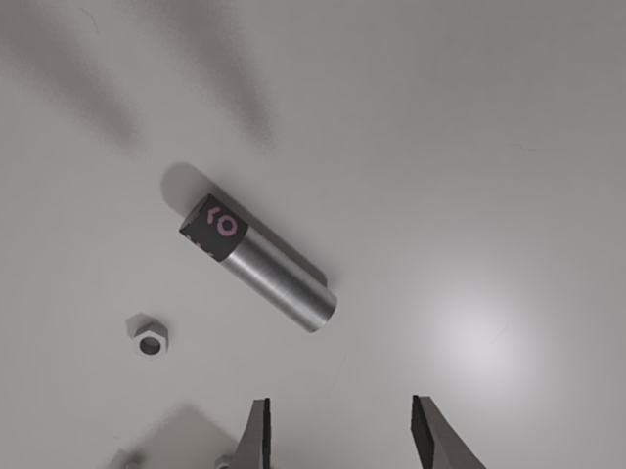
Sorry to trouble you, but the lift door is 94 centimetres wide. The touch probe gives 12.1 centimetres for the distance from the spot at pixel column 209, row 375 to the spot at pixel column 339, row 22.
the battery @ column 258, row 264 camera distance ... 17.1 centimetres
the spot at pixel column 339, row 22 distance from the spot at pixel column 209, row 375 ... 12.1 centimetres
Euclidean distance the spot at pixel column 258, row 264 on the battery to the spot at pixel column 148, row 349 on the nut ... 5.3 centimetres
